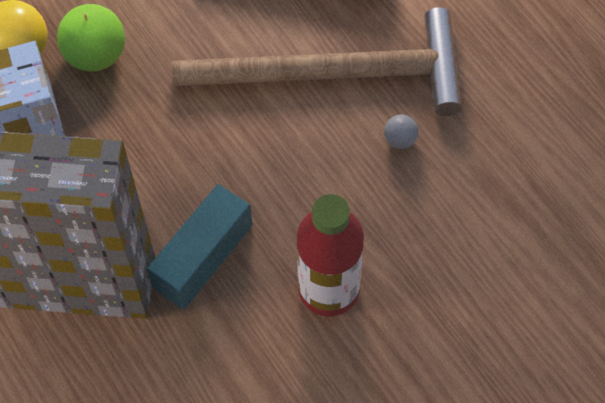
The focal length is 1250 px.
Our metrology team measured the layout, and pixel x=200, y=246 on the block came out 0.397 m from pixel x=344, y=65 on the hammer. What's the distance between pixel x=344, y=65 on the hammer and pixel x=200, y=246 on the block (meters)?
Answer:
0.397
